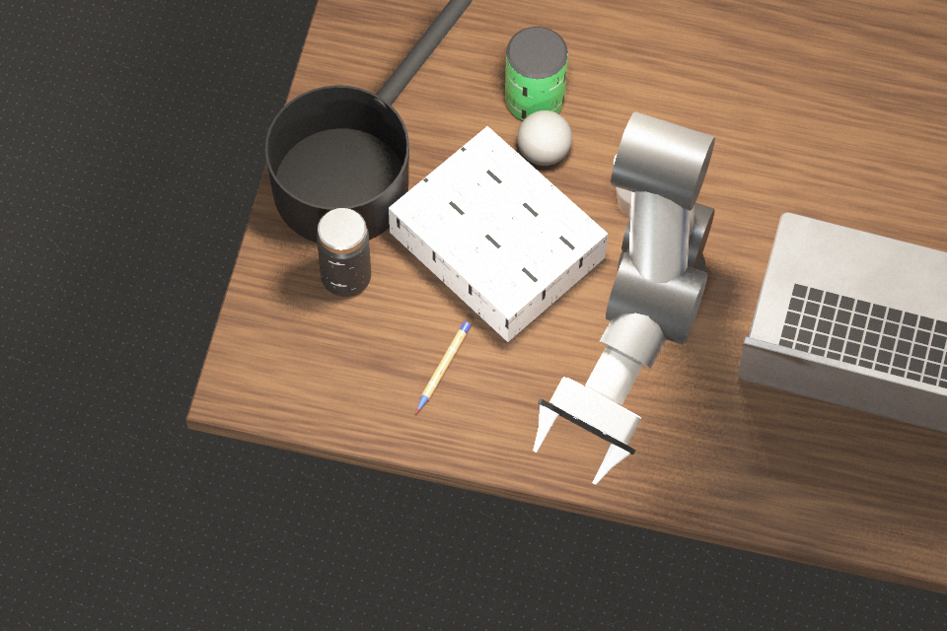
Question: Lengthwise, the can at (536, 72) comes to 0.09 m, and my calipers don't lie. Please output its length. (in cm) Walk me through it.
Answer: Actual size = 9.0 cm, as given
Answer: 9.0 cm
